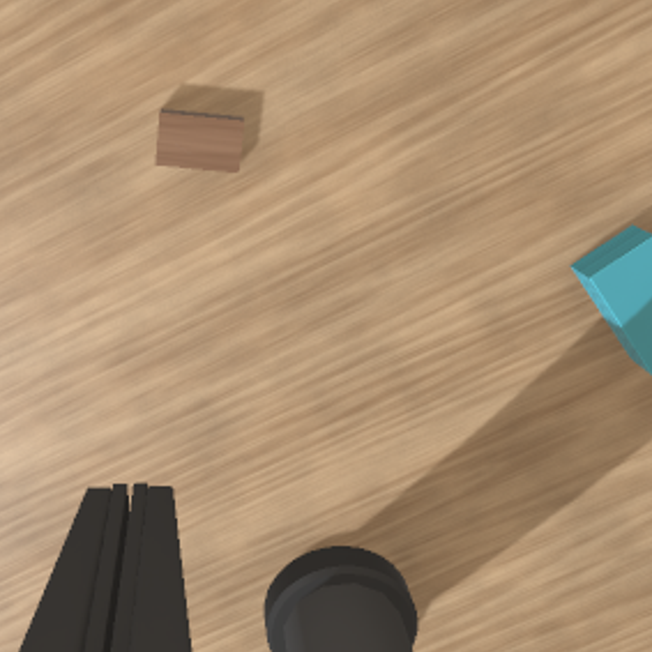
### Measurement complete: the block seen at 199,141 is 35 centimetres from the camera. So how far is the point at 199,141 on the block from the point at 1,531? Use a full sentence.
In the real scene, the point at 199,141 on the block and the point at 1,531 are separated by 26.1 centimetres, point to point.

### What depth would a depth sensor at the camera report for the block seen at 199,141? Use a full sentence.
In camera coordinates, the block seen at 199,141 has a depth of 35 centimetres.

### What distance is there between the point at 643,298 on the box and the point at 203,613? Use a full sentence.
The point at 643,298 on the box and the point at 203,613 are 31.1 centimetres apart.

